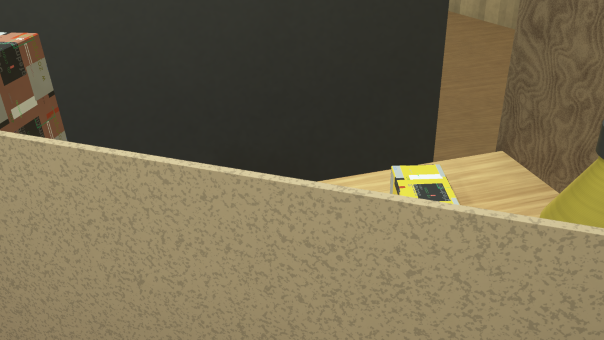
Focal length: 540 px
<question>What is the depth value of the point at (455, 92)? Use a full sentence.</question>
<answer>The distance from the camera to the point at (455, 92) is 302.6 cm.</answer>
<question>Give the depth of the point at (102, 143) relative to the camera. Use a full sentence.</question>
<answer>The range from the camera to the point at (102, 143) is 66.5 cm.</answer>
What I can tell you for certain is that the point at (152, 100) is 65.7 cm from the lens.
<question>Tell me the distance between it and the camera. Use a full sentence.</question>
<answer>The distance from the camera to the point at (152, 100) is 65.7 cm.</answer>
